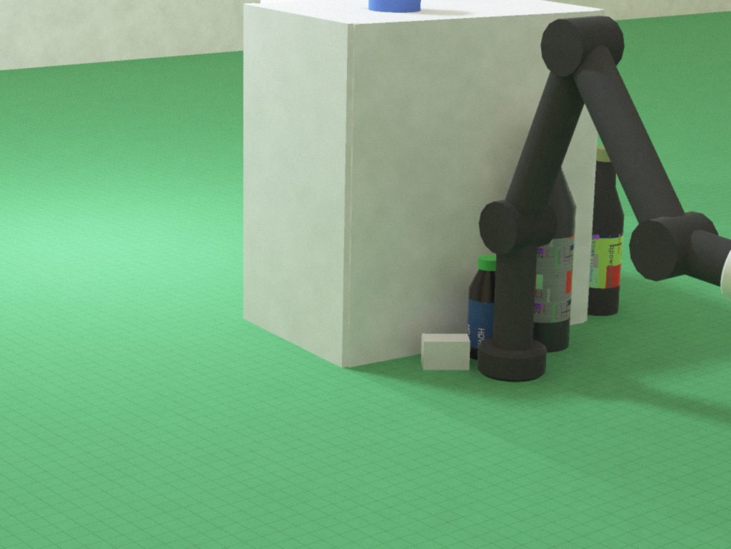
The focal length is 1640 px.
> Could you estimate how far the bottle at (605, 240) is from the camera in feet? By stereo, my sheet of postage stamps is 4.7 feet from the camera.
7.3
